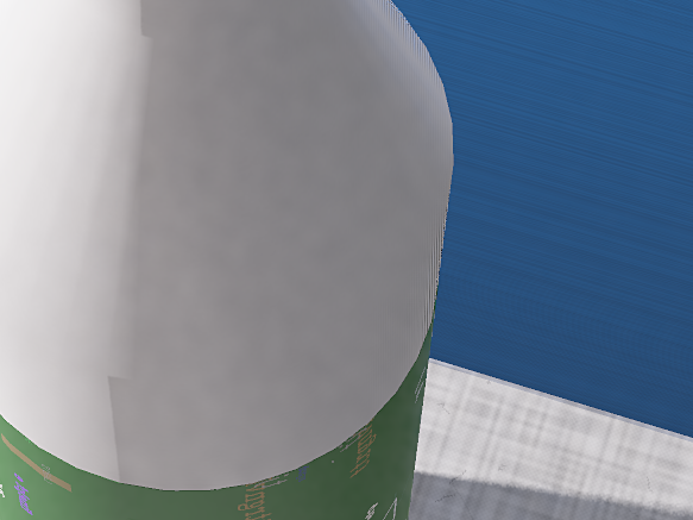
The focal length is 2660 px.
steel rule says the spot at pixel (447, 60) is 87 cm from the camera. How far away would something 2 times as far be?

174 cm

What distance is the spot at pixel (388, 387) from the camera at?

around 30.6 cm

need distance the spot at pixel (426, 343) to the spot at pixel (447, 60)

around 55.9 cm

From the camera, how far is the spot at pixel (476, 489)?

around 43.2 cm

